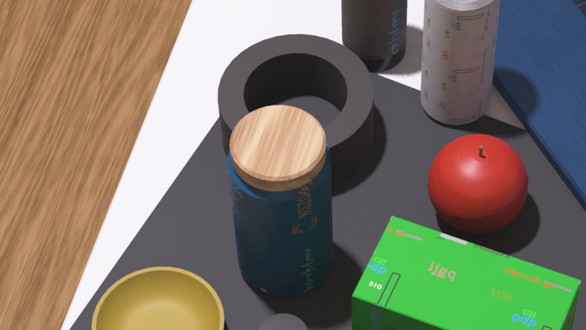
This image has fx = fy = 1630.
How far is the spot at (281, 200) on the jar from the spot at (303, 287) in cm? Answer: 10.7 cm
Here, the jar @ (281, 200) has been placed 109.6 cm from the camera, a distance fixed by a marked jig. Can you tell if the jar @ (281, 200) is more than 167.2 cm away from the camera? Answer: No
